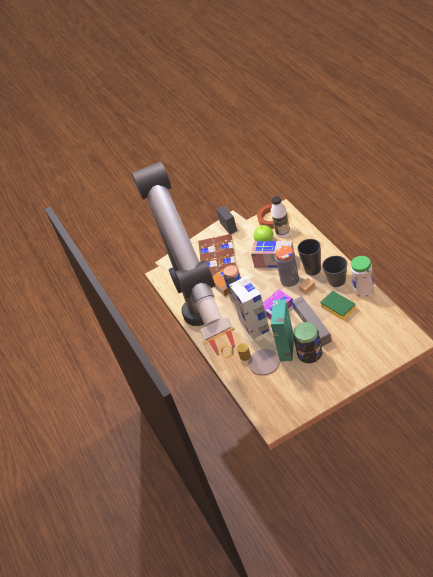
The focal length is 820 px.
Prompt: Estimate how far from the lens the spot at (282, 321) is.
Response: 241 cm.

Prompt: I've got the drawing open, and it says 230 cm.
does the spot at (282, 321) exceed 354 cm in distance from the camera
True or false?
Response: False.

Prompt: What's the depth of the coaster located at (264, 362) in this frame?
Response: 243 cm.

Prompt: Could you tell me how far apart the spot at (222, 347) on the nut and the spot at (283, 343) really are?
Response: 22 cm.

